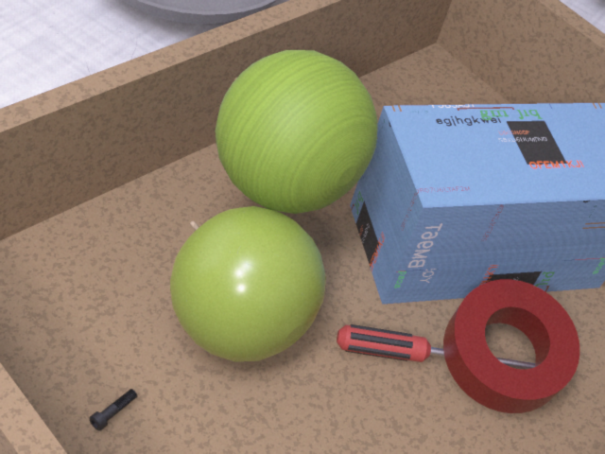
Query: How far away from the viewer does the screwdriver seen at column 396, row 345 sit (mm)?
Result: Approximately 458 millimeters
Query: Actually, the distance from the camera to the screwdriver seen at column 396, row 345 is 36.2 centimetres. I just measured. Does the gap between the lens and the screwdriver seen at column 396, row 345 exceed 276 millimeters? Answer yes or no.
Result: Yes
